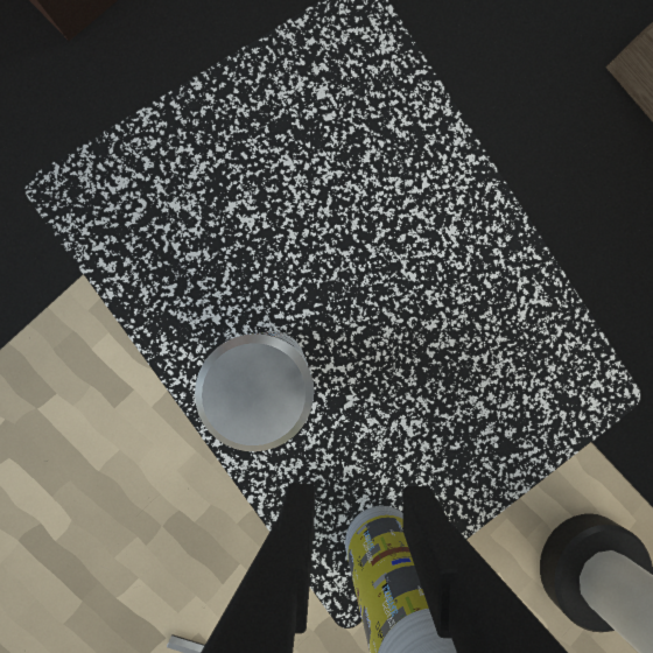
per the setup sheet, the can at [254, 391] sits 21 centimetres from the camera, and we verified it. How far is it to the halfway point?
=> 10.5 centimetres
